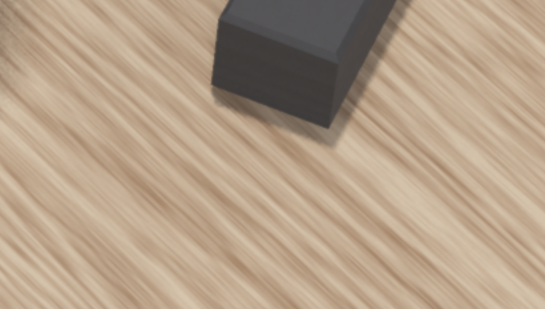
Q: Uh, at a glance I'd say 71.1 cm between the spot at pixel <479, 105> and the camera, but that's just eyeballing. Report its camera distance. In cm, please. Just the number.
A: 79.4
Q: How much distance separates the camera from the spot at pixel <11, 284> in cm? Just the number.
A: 75.5
